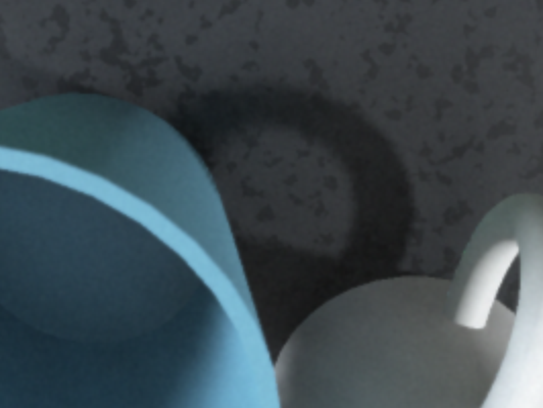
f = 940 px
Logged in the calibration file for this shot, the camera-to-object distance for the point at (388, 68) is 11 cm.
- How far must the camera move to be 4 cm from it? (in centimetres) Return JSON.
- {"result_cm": 7}
